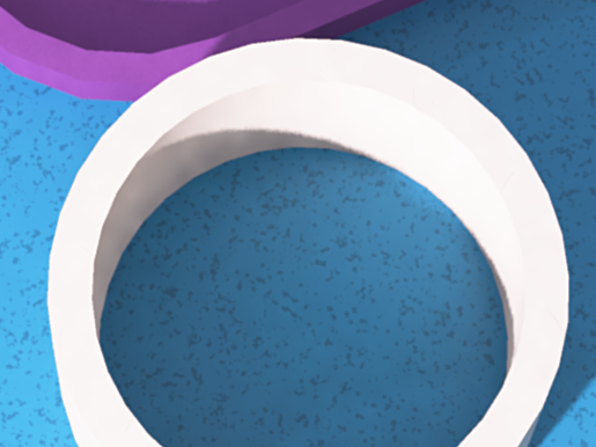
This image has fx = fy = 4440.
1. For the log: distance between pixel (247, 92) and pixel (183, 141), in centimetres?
~1.9 cm
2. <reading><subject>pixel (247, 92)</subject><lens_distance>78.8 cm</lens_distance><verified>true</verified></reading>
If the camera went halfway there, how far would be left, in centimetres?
39.4 cm
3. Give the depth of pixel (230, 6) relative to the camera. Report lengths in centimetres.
~83.6 cm
